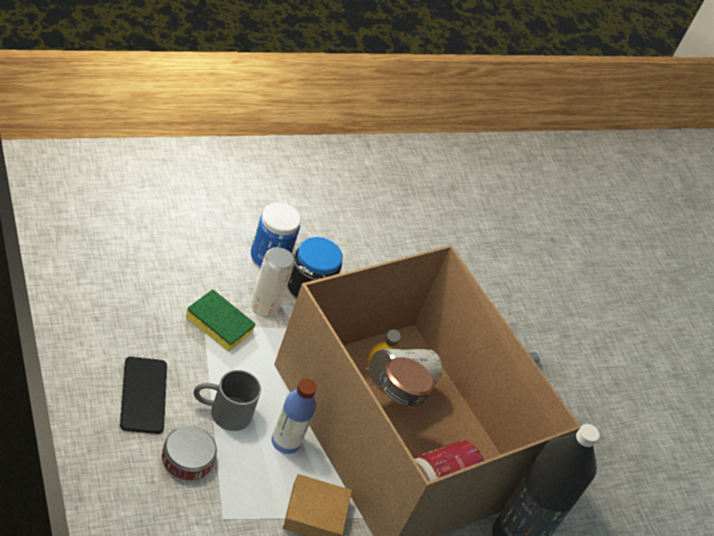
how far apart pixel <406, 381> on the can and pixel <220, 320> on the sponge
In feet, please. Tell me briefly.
About 1.2 feet.
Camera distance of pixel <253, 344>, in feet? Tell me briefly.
Somewhere near 7.2 feet.
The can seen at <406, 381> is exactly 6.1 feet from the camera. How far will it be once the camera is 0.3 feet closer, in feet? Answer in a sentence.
It works out to 5.8 feet.
